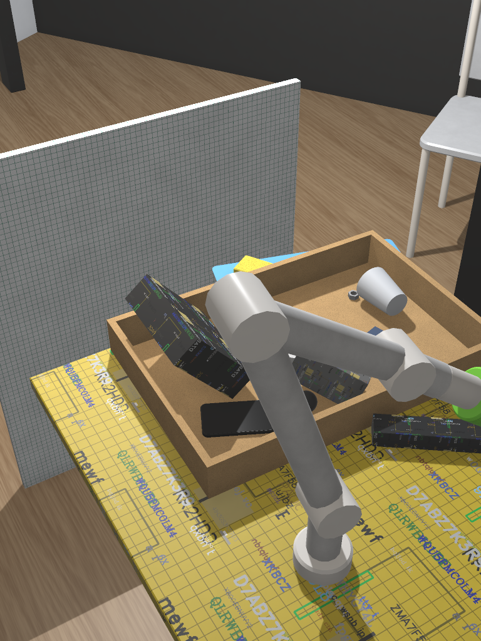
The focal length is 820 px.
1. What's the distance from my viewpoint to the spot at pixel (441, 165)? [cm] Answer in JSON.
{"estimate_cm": 346.9}
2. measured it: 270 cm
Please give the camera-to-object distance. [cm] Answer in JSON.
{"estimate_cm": 270}
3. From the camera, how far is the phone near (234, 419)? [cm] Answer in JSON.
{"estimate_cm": 108.4}
